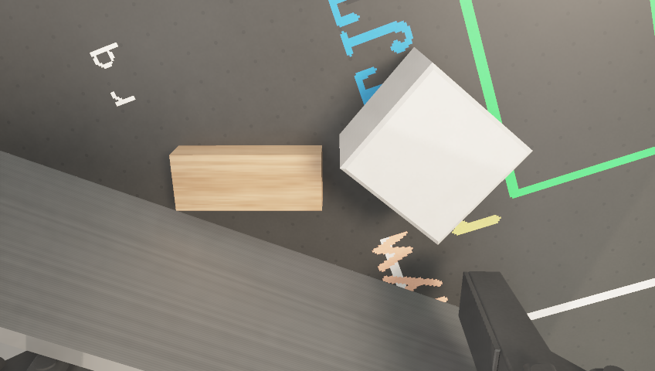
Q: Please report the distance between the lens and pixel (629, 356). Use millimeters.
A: 190
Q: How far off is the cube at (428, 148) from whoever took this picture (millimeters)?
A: 128
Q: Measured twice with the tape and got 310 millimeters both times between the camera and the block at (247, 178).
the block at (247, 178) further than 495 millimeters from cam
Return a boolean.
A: False
